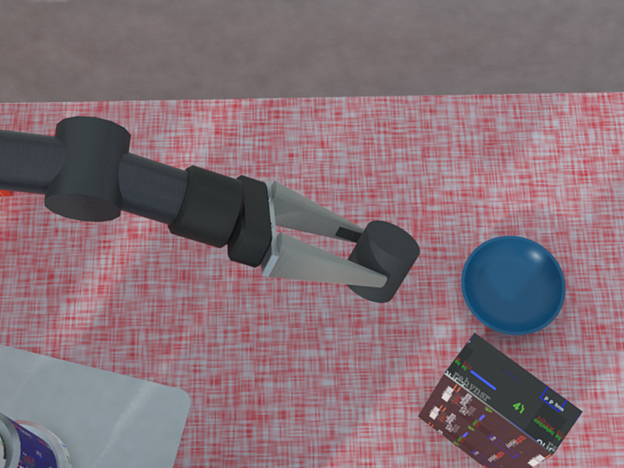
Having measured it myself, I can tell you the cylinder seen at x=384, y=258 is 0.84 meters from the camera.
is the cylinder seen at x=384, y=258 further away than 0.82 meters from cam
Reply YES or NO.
YES

